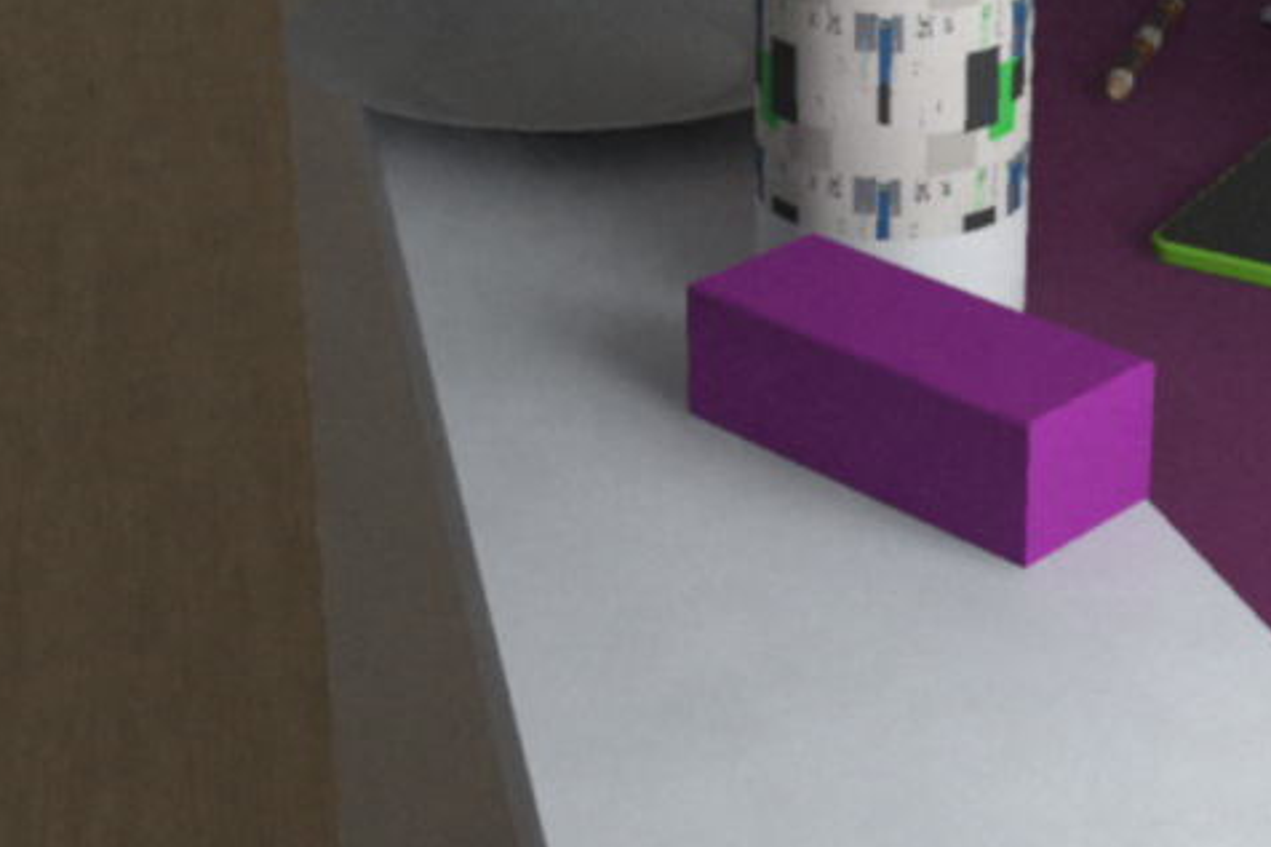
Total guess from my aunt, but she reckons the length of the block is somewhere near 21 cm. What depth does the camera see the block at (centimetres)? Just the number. 74.7
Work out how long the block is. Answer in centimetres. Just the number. 14.4
